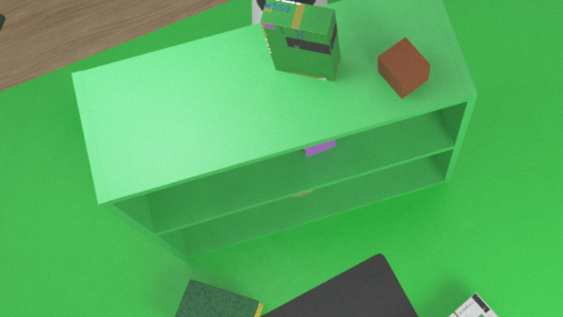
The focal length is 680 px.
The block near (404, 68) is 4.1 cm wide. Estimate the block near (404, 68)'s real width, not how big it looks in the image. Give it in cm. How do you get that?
Actual size = 4.1 cm (from the question)
So the width is 4.1 cm.
